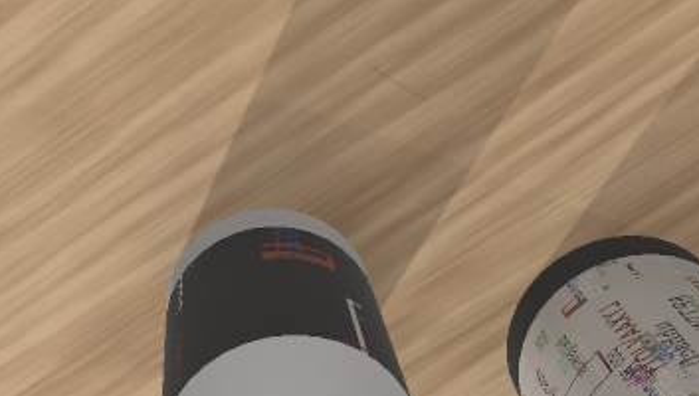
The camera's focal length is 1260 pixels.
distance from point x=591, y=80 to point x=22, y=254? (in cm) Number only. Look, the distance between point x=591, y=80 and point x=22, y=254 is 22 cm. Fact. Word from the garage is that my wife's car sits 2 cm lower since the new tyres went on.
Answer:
22
